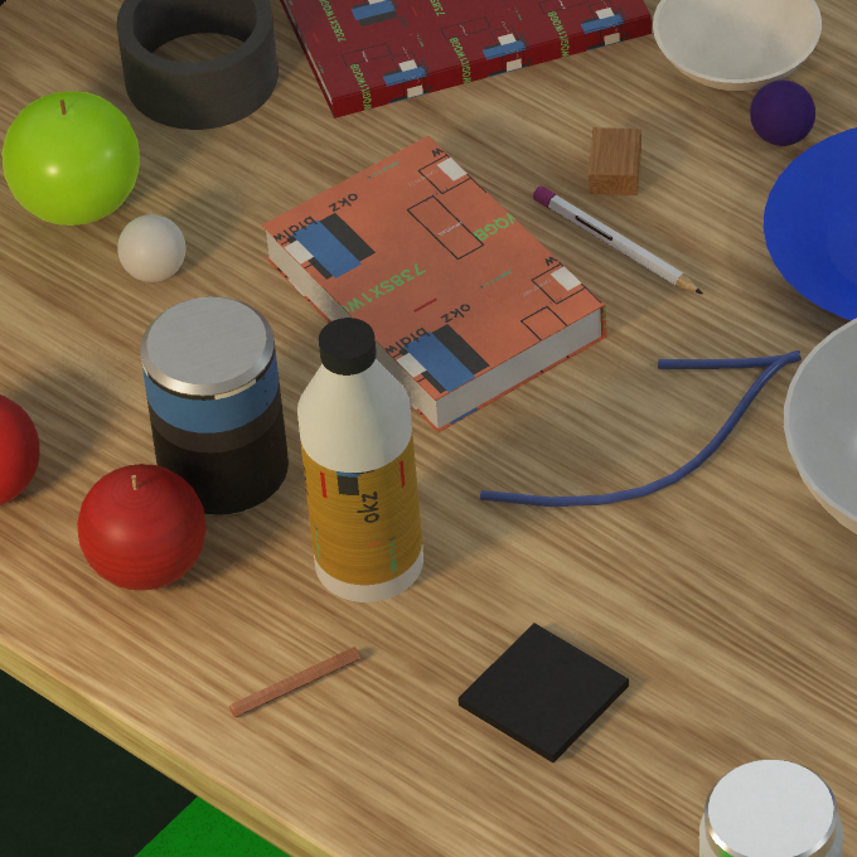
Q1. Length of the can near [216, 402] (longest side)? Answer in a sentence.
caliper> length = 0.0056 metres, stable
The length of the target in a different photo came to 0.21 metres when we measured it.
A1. I think there's been a mix-up: it looks like 0.13 metres, not 0.0056 metres.

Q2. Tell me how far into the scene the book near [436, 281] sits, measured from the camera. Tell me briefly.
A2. Depth: 2.82 metres.

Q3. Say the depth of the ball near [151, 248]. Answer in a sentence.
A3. The ball near [151, 248] sits about 2.82 metres away.

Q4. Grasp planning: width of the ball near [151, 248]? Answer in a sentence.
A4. I'd say 0.04 metres.

